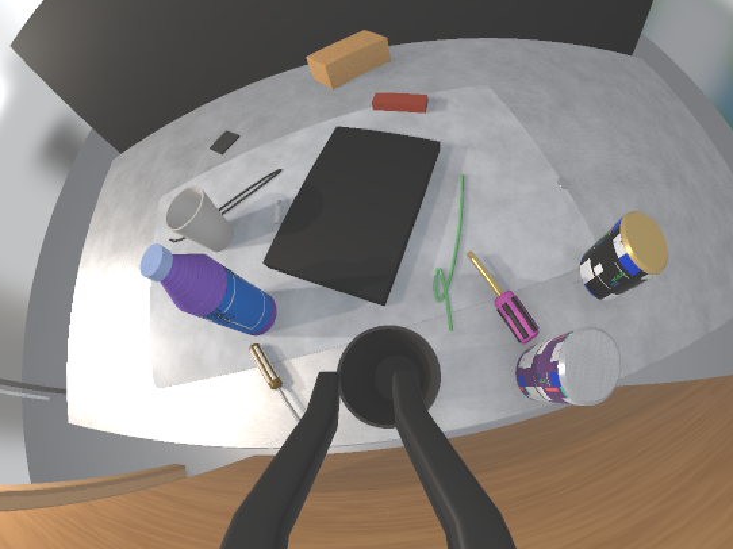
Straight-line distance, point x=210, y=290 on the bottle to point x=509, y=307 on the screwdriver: 305 mm.
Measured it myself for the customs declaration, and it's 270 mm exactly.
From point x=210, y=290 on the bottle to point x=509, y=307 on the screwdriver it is 270 mm.
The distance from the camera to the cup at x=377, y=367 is 291 mm.
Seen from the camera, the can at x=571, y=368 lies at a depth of 165 mm.
